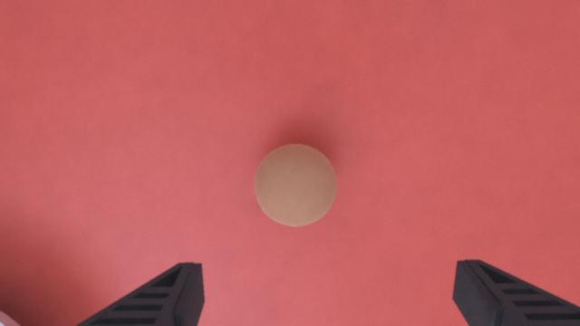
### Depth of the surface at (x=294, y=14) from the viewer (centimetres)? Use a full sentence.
The camera sees the surface at (x=294, y=14) at a depth of 19.6cm.

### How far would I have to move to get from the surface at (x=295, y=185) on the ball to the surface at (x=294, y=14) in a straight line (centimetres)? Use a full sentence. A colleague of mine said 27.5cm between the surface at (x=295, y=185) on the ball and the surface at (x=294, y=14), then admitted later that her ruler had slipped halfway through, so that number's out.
A straight line from the surface at (x=295, y=185) on the ball to the surface at (x=294, y=14) would be 8.2cm long.

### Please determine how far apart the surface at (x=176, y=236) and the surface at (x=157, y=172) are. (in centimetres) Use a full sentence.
The vector from the surface at (x=176, y=236) to the surface at (x=157, y=172) has a length of 3.9cm.

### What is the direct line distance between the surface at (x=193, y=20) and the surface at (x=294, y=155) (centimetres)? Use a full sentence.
Measured point to point, the surface at (x=193, y=20) and the surface at (x=294, y=155) are 8.2cm apart.

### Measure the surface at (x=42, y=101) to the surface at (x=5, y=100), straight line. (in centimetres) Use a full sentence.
Between the surface at (x=42, y=101) and the surface at (x=5, y=100), the distance is 1.9cm.

